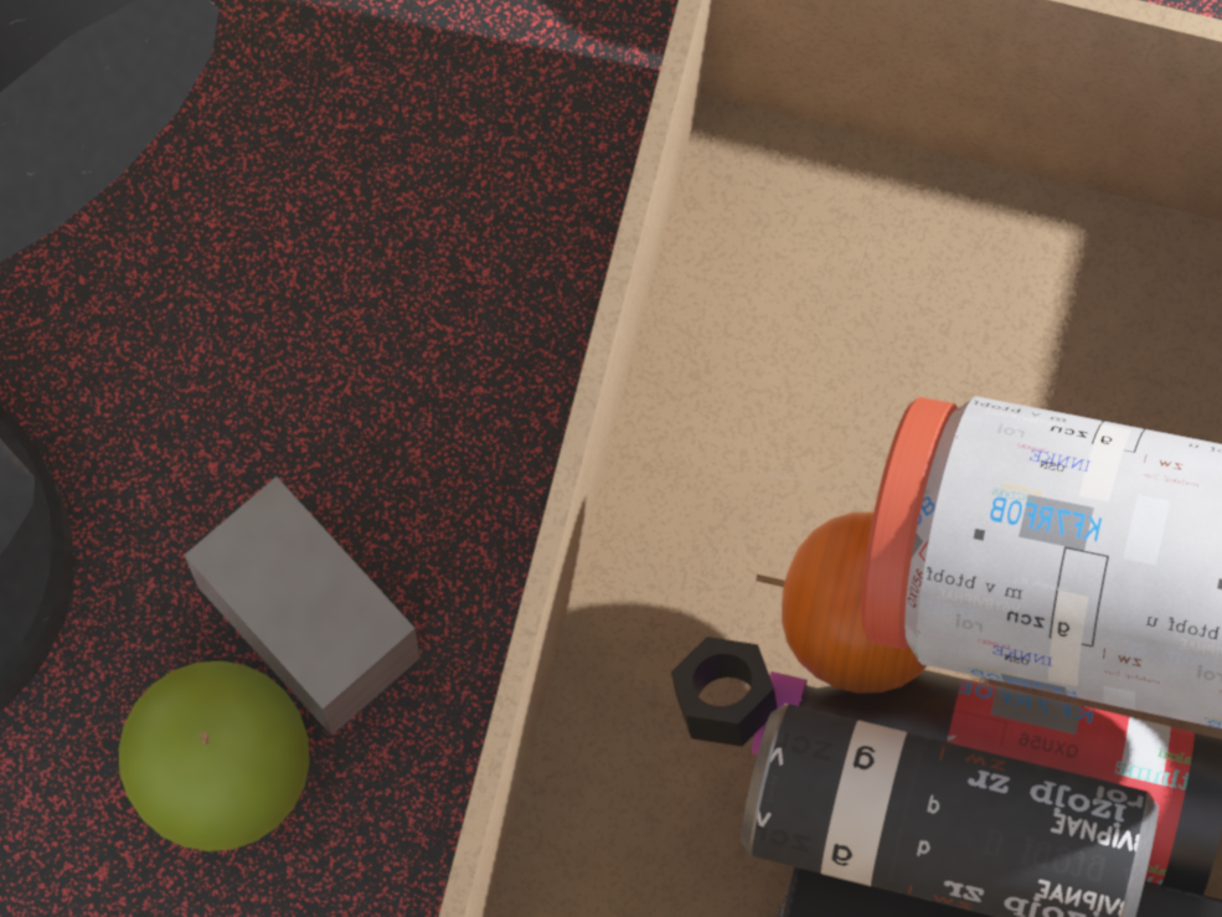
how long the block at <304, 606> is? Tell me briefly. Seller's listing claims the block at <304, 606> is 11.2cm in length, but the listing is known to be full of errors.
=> close to 8.5cm
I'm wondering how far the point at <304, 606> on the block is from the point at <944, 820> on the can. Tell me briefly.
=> approx 24.4cm
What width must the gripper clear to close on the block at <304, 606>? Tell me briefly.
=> Looks like 4.7cm.
